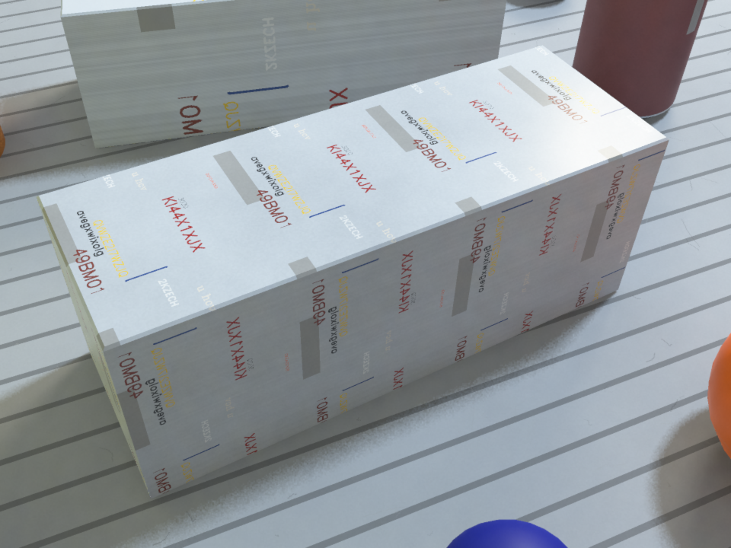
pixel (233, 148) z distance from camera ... 26.6 cm
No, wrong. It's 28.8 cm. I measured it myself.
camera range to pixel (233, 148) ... 28.8 cm
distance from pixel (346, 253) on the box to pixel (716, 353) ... 17 cm
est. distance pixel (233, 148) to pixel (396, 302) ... 7.8 cm
